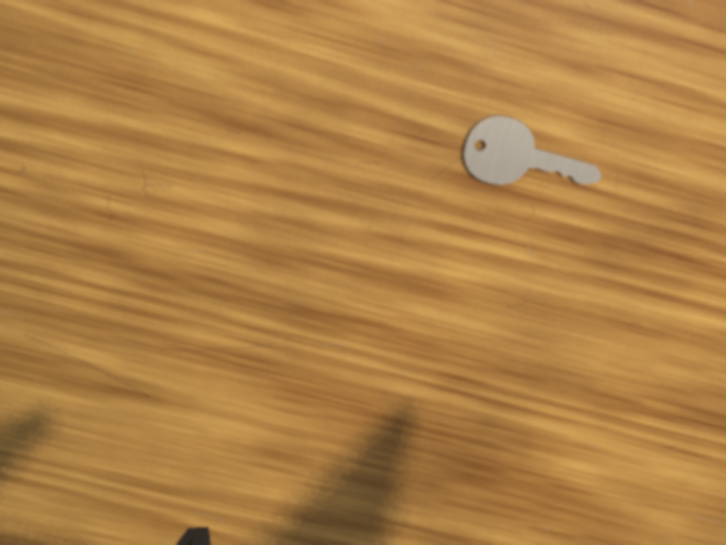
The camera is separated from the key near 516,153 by 29.9 cm.
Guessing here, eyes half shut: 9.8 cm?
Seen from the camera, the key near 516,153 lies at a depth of 29.9 cm.
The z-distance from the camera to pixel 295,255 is 31.9 cm.
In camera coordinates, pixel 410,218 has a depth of 31.3 cm.
